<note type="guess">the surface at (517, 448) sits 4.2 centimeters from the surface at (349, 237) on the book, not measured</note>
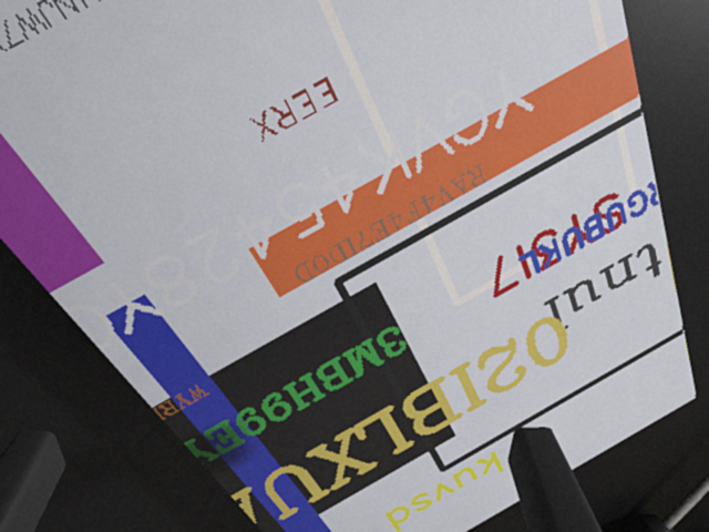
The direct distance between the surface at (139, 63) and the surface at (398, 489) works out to 12.2 centimeters.
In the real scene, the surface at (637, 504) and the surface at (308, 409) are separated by 14.7 centimeters, point to point.
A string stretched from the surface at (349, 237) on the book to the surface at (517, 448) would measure 5.3 centimeters.
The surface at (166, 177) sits 10.9 centimeters from the camera.
